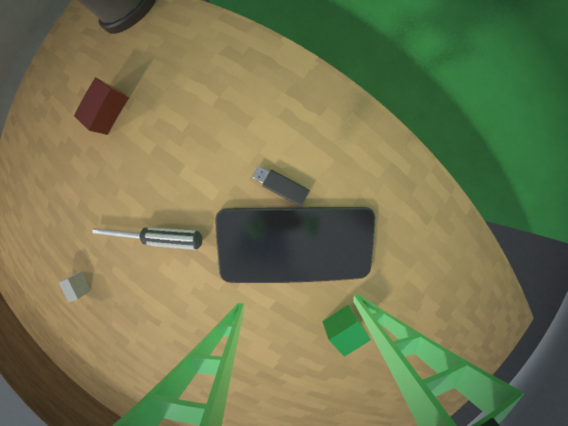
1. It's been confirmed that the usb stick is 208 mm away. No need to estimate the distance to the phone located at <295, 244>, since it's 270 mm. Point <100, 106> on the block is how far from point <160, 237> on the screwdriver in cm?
19.1 cm.
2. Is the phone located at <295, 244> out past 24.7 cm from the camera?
Yes.
